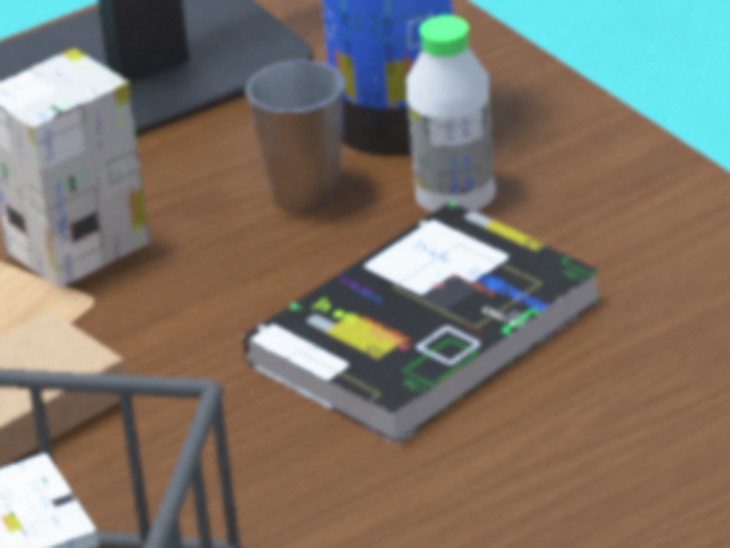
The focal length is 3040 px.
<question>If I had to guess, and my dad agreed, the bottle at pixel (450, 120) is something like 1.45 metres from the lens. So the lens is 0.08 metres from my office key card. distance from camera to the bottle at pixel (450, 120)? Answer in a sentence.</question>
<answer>The camera is 1.98 metres from the bottle at pixel (450, 120).</answer>
